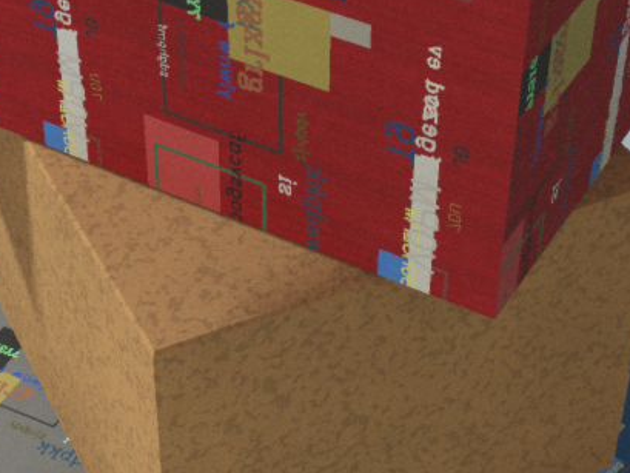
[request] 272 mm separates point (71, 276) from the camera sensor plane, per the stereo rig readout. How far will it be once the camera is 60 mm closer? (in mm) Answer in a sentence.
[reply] Going by the figure you gave, it's 212 mm.
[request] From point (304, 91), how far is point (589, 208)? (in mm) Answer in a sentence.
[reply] Going straight from point (304, 91) to point (589, 208) covers 56 mm.
